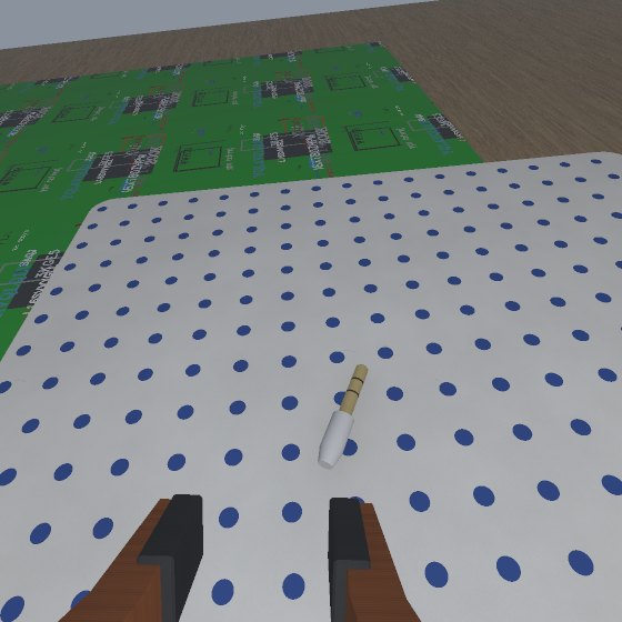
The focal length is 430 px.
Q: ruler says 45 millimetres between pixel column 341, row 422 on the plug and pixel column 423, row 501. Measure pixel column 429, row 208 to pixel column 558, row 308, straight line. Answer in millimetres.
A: 122
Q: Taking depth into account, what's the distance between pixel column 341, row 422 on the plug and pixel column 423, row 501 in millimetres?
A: 45
